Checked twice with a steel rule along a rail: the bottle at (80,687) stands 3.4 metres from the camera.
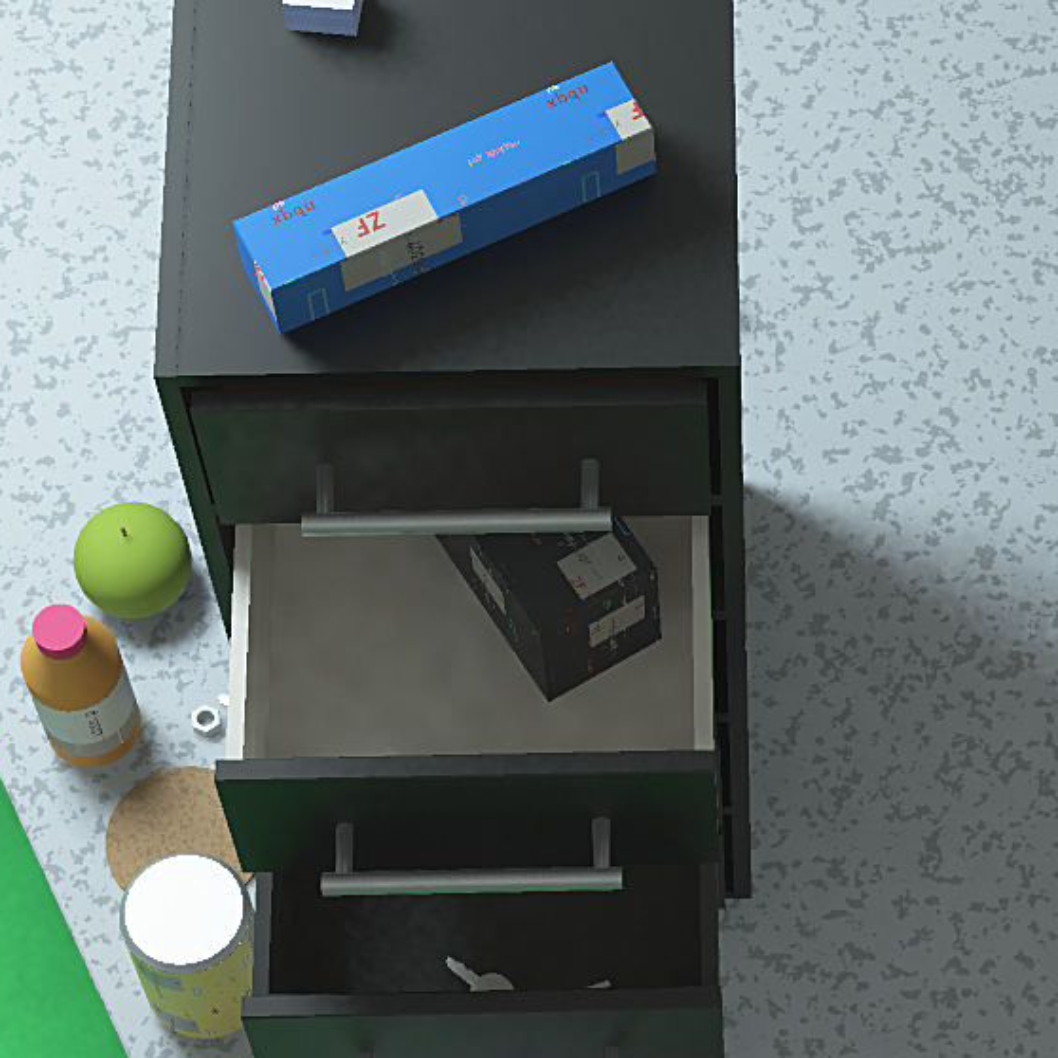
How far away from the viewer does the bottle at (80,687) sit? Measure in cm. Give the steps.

Depth: about 340.0 cm (as stated)
No estimate is needed, so the answer is 340.0 cm.
